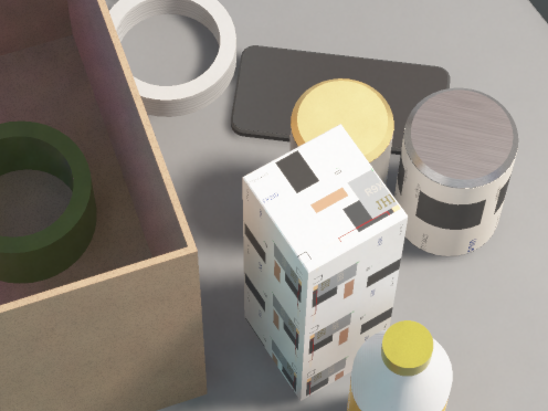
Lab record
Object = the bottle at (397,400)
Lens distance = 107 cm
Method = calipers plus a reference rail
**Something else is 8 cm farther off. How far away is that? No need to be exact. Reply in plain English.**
It works out to 115 cm.

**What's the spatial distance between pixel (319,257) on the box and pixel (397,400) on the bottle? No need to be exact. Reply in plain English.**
11 cm

